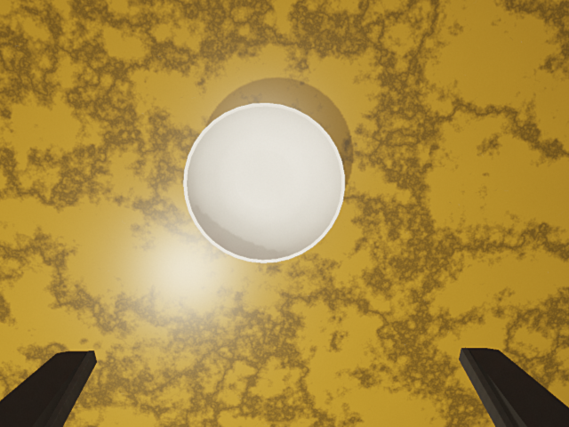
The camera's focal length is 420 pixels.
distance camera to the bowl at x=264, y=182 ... 0.452 meters.
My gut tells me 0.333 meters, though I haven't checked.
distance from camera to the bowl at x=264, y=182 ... 0.452 meters.
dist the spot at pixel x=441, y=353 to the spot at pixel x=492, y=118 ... 0.283 meters.
